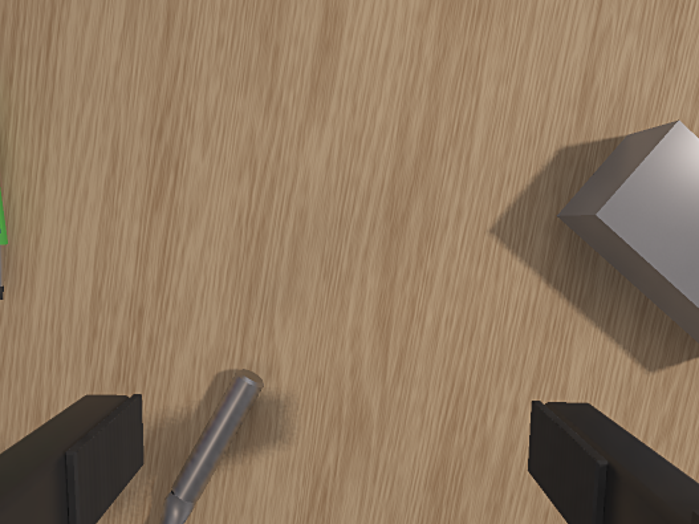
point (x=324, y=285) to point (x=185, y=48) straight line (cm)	10.8
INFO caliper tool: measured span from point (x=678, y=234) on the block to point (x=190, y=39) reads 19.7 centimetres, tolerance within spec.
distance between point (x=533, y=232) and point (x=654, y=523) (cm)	14
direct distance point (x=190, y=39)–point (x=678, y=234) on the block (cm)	19.7
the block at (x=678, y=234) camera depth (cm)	18.6
